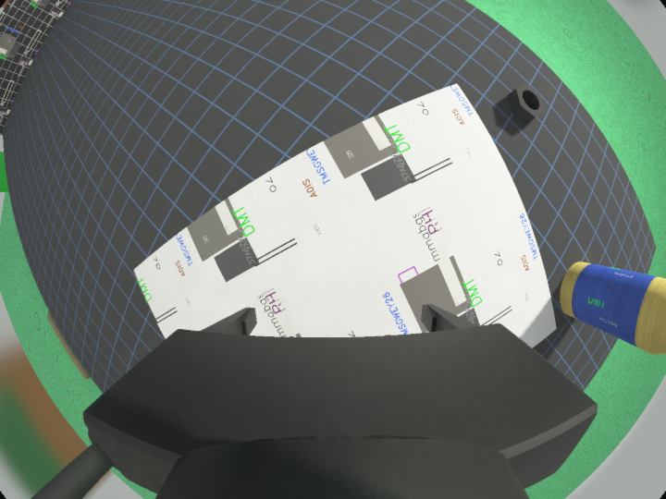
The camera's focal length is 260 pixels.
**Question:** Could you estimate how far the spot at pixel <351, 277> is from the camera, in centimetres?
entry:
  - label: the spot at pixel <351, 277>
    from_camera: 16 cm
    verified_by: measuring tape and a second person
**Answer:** Depth: 16 cm.

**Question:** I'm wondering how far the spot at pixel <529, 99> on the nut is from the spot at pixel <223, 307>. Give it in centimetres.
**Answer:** 28.3 cm

